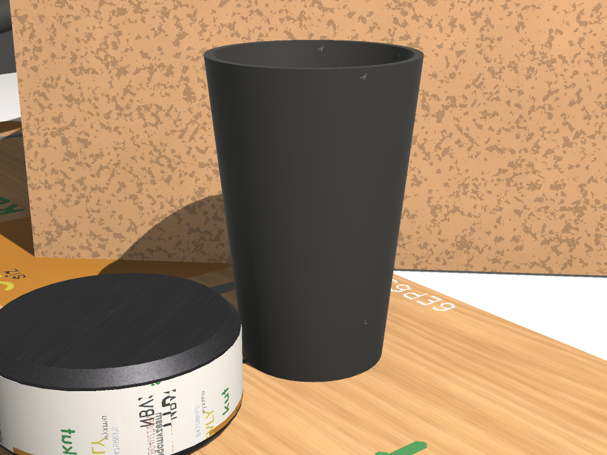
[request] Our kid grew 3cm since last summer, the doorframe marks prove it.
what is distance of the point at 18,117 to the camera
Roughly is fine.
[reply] I'd say 79cm.
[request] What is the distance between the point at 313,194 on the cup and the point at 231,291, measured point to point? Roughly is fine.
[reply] It's about 12cm.
